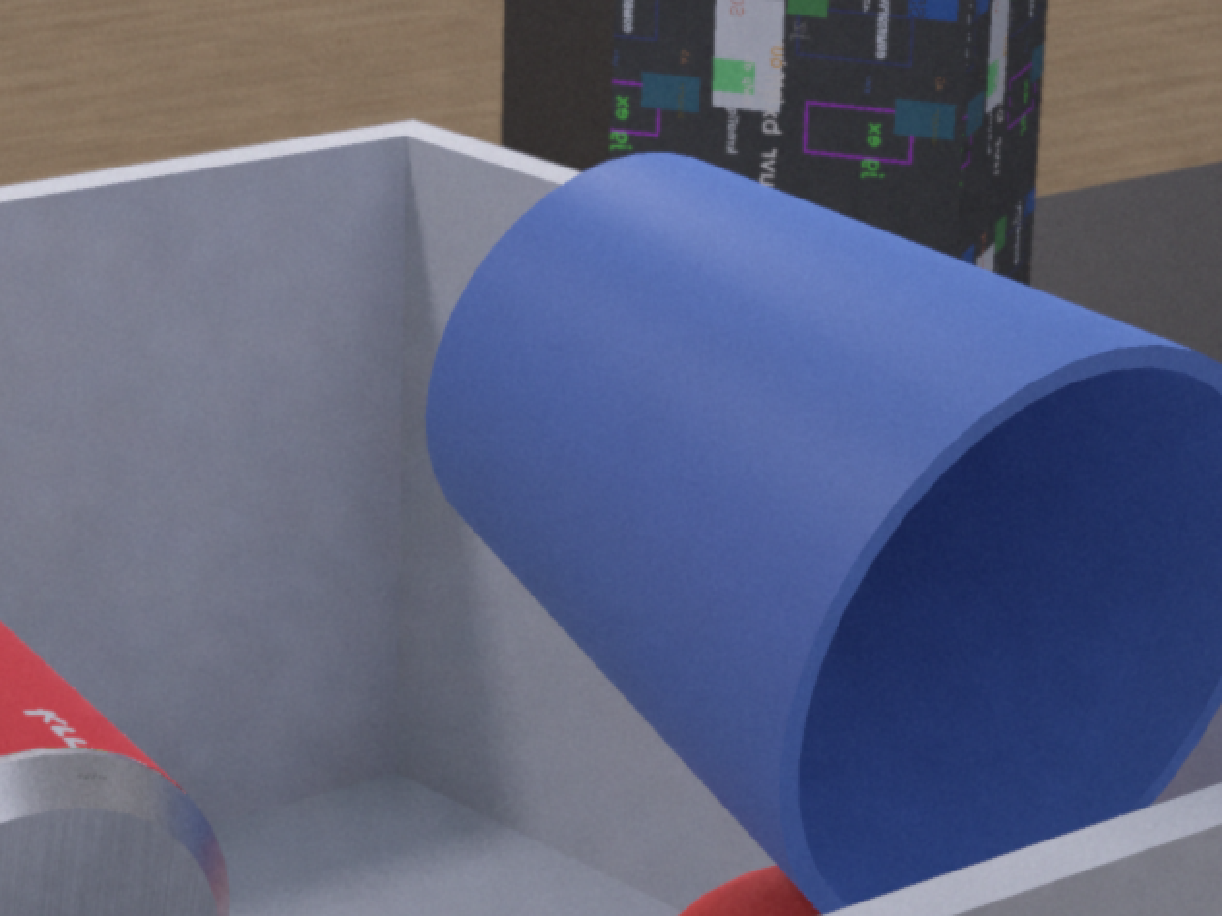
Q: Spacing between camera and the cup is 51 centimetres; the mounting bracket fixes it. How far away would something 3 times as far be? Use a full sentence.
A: Going by the figure you gave, it's 153 centimetres.
